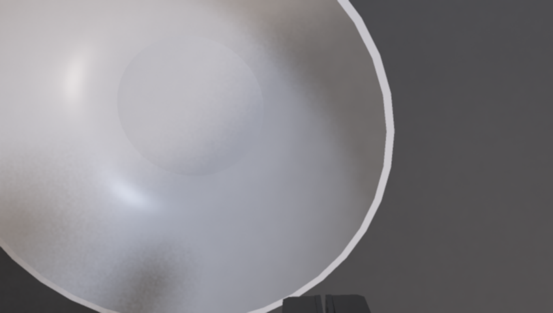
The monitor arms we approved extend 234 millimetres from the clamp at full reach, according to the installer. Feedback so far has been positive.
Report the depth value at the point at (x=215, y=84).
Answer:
247 millimetres
